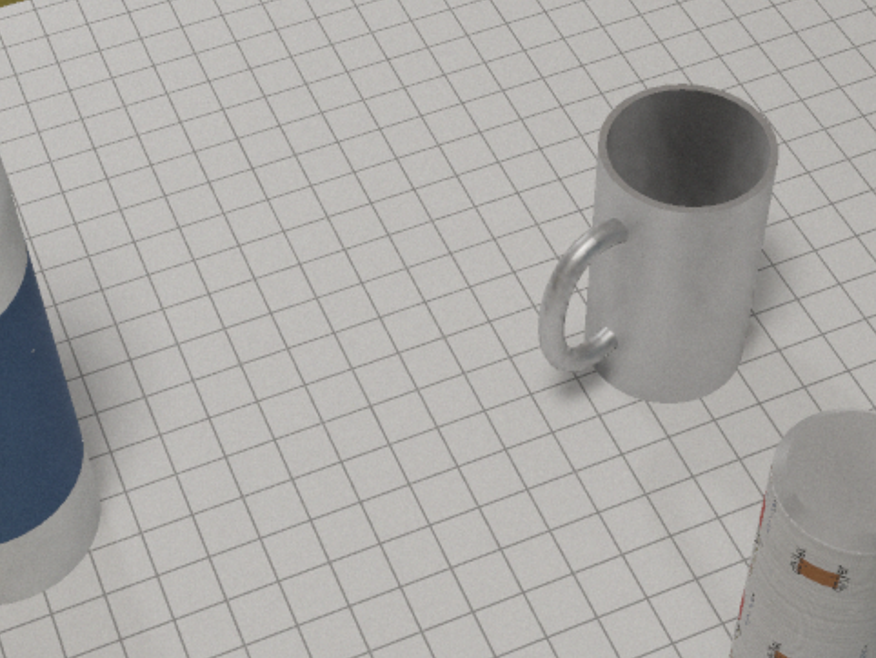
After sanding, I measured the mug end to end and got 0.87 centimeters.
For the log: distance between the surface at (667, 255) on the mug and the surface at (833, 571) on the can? around 15.6 centimeters
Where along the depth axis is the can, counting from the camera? around 55.4 centimeters
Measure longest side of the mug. I think there's been a mix-up: it looks like 12.8 centimeters, not 0.87 centimeters.
